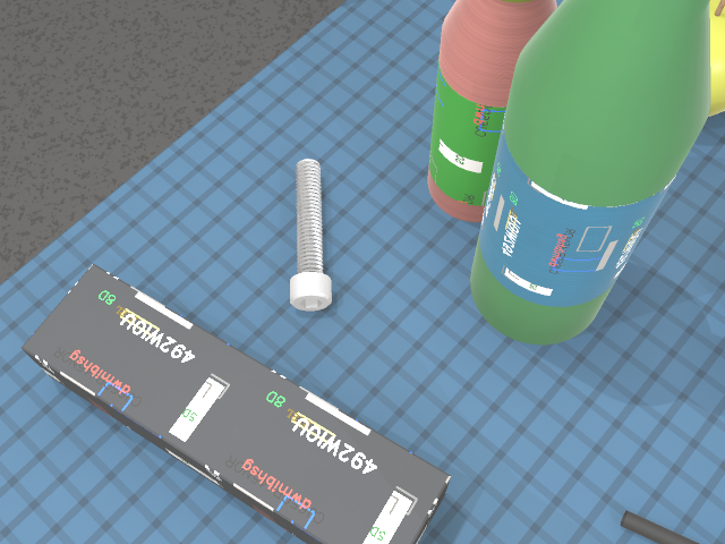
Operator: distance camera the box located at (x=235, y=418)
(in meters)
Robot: 0.314
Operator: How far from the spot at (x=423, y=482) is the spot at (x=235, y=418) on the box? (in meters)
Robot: 0.075
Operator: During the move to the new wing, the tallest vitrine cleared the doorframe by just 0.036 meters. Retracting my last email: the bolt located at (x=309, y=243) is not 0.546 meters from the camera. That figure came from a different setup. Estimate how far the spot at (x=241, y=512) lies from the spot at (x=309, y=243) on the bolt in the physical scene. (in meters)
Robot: 0.12
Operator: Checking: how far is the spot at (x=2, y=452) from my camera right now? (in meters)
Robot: 0.345
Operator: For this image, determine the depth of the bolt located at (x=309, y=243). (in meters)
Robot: 0.372
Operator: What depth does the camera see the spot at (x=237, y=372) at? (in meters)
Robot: 0.322
